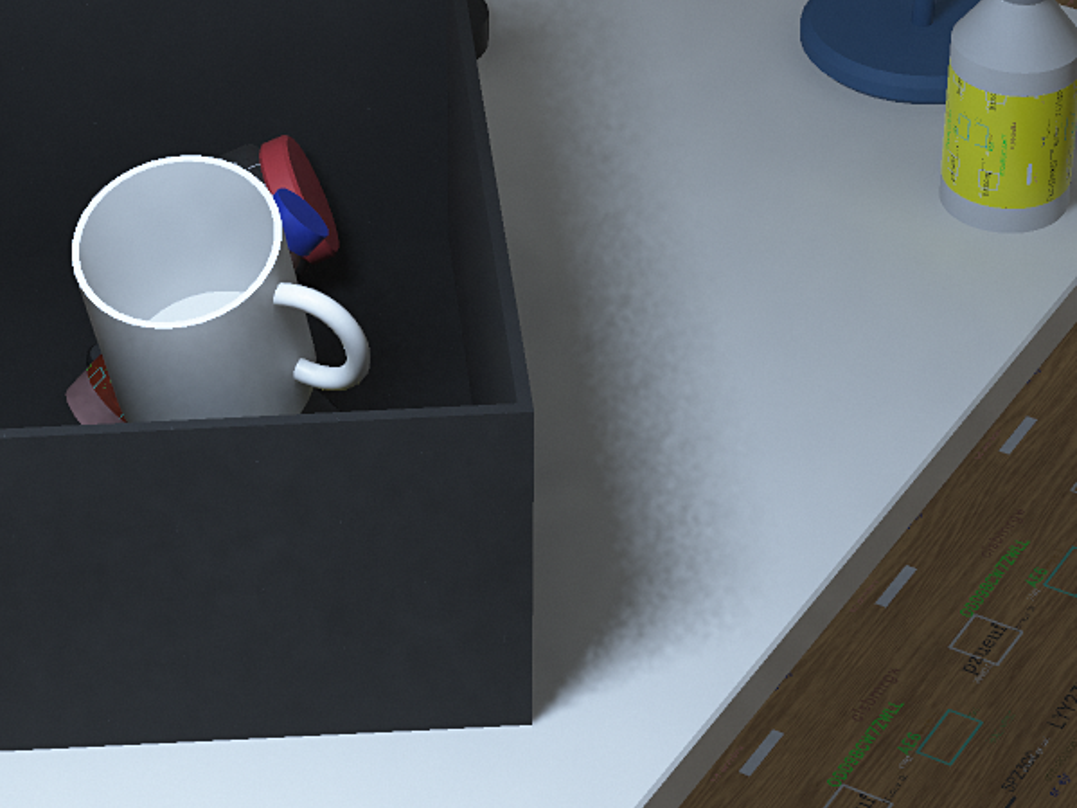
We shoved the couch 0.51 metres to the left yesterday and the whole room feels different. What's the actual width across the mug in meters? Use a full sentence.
Edge to edge, the mug spans 0.09 metres.
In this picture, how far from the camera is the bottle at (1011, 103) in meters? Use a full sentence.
The camera sees the bottle at (1011, 103) at a depth of 1.98 metres.
